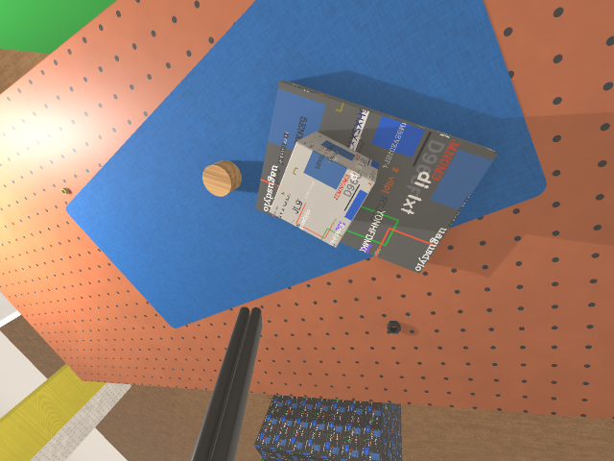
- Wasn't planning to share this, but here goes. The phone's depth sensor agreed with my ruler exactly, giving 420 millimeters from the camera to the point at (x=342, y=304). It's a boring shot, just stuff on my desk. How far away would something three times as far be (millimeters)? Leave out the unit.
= 1260
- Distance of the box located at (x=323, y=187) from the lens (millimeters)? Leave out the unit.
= 238
